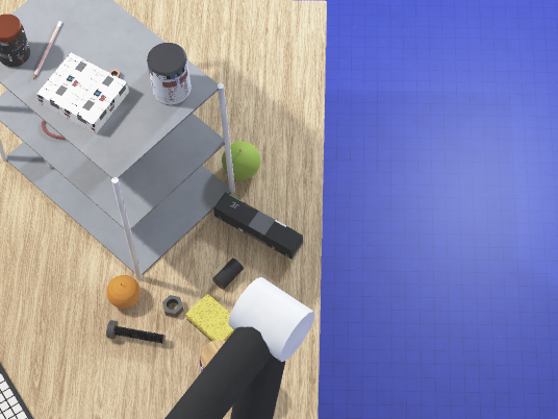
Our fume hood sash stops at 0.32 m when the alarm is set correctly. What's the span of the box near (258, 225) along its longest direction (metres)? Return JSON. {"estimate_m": 0.2}
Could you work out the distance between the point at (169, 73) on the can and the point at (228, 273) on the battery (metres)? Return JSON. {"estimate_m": 0.54}
